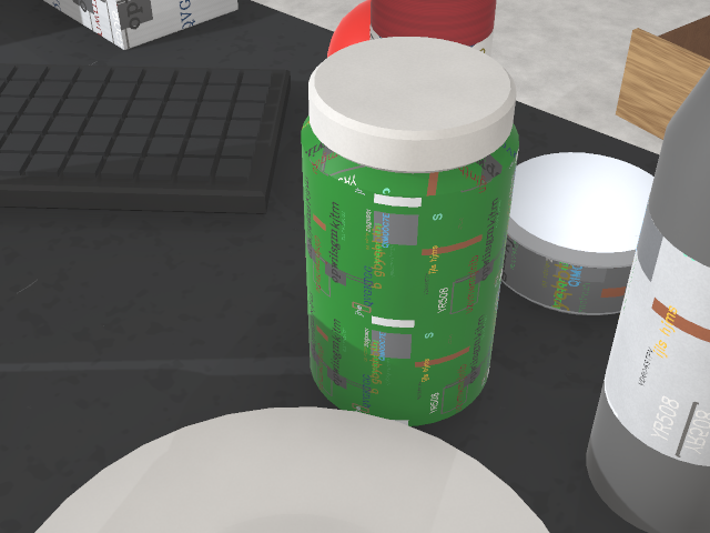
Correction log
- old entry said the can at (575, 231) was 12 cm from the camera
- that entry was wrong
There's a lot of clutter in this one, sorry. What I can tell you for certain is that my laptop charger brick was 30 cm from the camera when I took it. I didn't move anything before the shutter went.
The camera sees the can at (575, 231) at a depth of 39.7 cm.
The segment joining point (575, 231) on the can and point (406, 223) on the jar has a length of 13.1 cm.
